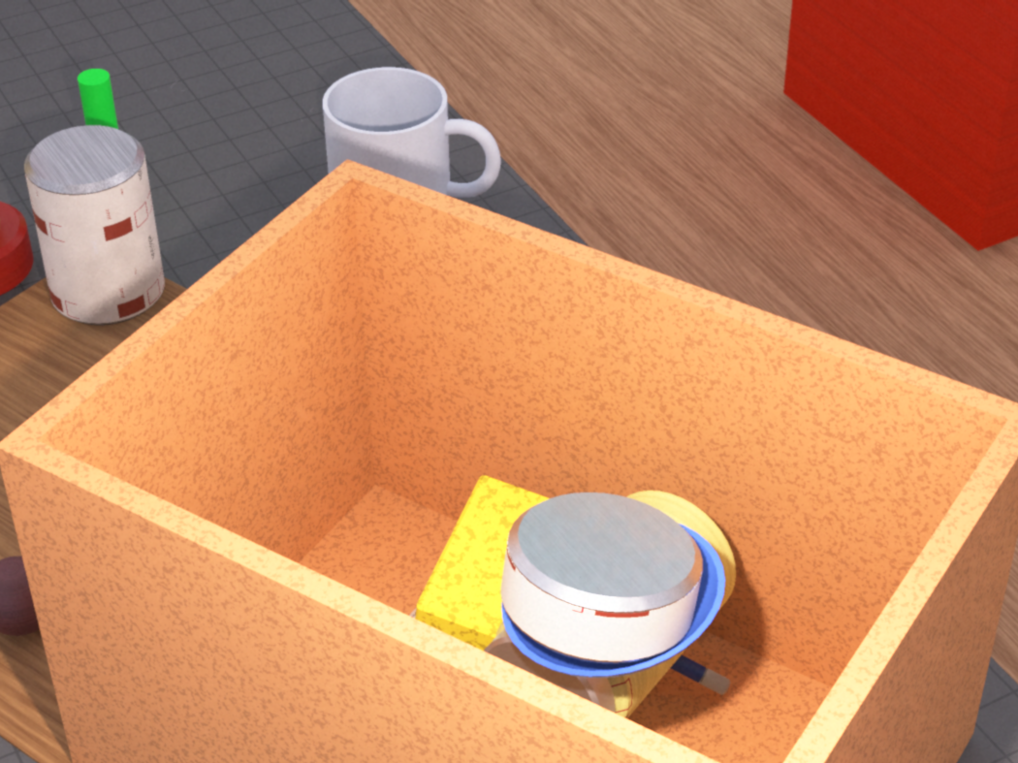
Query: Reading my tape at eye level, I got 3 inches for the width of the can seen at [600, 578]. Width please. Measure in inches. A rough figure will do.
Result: 3 inches.
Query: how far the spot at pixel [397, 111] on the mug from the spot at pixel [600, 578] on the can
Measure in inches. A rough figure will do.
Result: 22 inches.
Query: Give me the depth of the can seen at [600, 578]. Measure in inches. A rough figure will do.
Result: 30 inches.
